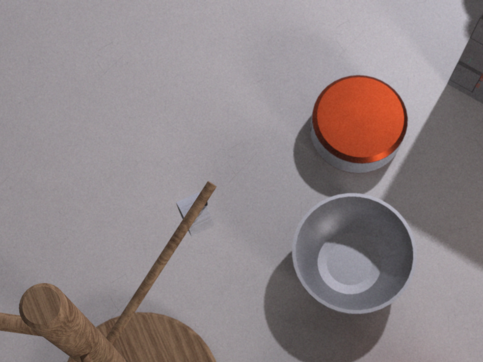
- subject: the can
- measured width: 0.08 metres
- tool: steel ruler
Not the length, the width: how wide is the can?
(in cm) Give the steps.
Actual size: about 8.0 cm (from the question)
No estimate is needed, so the answer is 8.0 cm.
